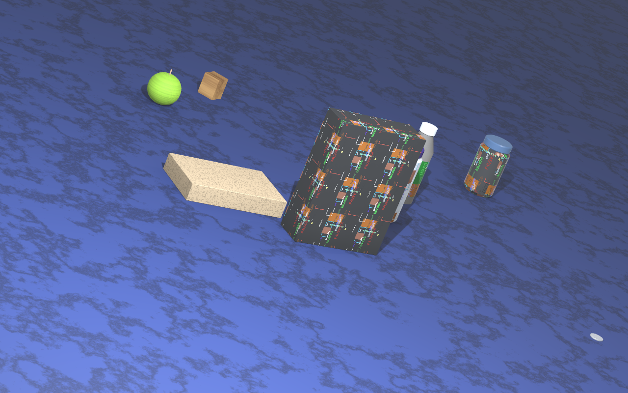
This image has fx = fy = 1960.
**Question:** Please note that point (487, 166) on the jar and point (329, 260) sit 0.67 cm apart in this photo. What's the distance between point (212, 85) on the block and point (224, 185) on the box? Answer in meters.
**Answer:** ~0.52 meters

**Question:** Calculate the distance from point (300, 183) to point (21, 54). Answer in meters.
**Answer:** ~0.63 meters

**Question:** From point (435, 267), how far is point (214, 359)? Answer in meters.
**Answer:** ~0.74 meters

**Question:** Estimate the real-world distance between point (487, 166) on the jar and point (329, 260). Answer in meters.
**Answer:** About 0.67 meters, going by the photo. Is 0.67 cm a typo?

